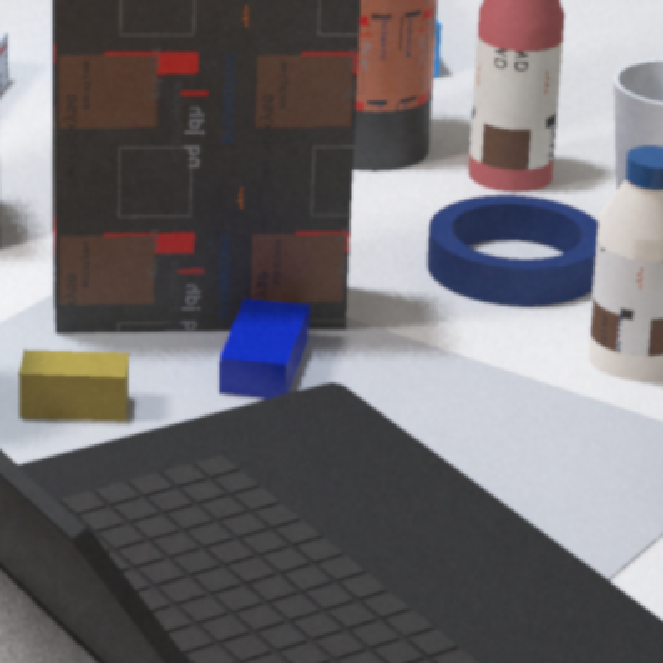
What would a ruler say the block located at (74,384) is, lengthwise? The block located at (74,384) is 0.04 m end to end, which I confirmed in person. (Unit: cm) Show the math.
Real span ~ 4.0 cm (from the question)
So the length is 4.0 cm.
